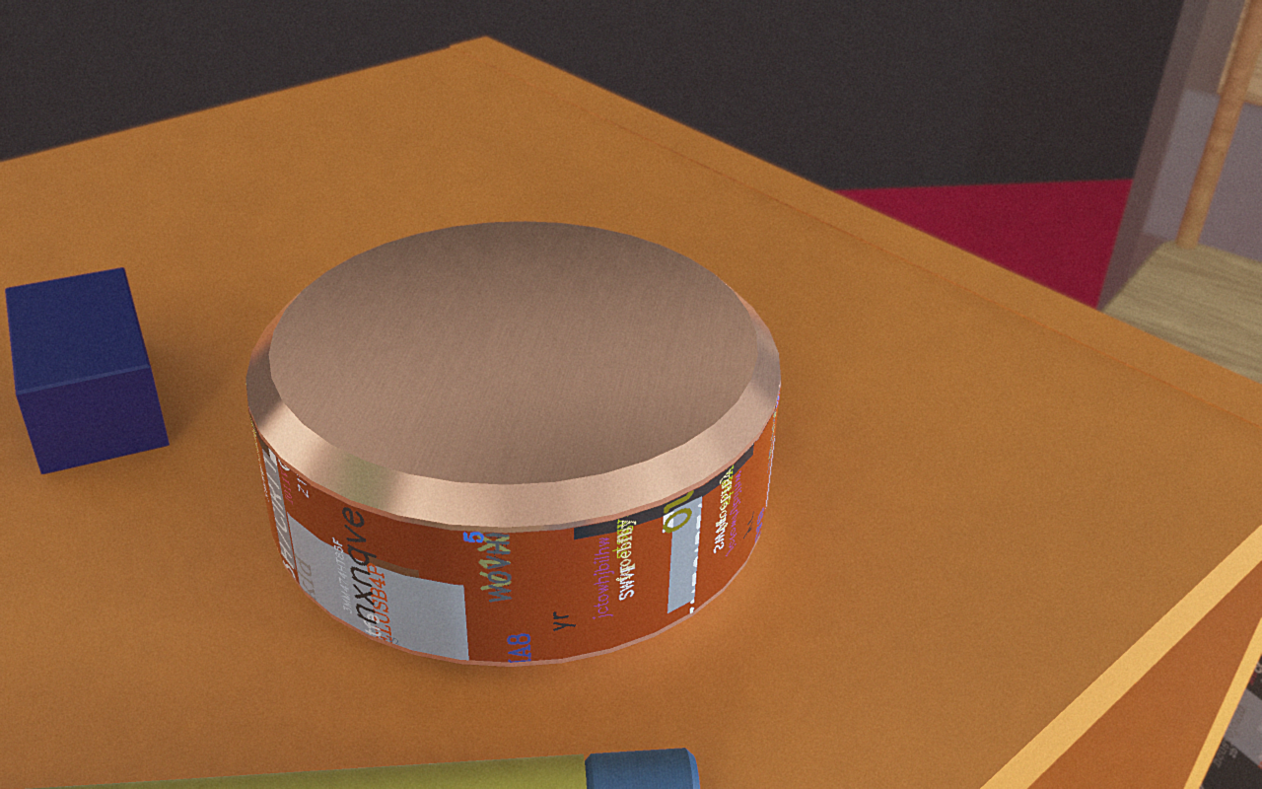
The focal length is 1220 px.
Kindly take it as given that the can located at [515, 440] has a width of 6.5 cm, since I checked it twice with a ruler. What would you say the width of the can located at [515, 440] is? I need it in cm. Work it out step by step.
Physical size ≈ 6.5 cm (as stated)
So the width is 6.5 cm.
